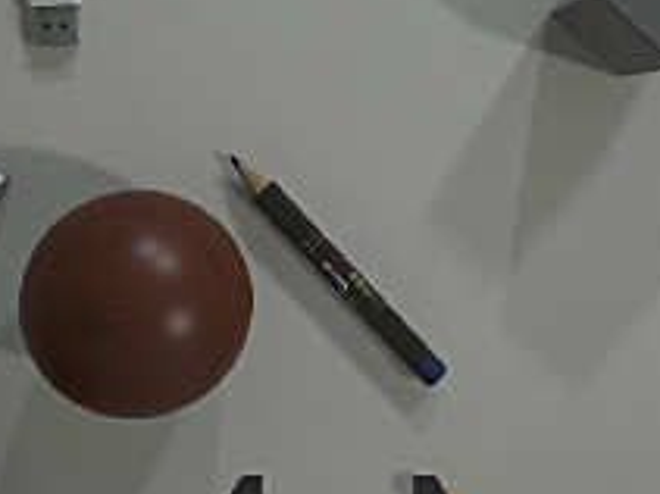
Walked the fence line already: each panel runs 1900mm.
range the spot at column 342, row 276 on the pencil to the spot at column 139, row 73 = 92mm
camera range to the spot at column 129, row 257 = 238mm
